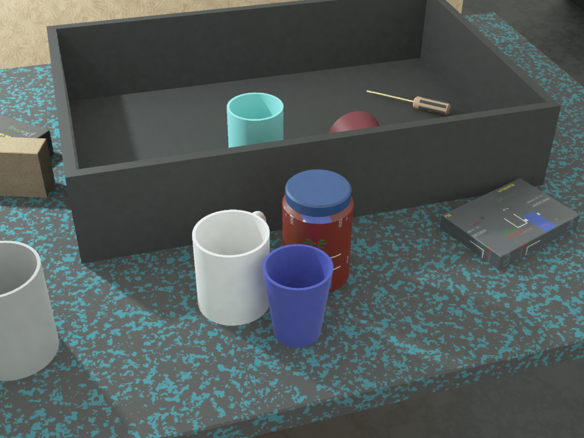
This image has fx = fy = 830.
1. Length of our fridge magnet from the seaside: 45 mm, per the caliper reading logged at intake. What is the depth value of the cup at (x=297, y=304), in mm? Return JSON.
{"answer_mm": 811}
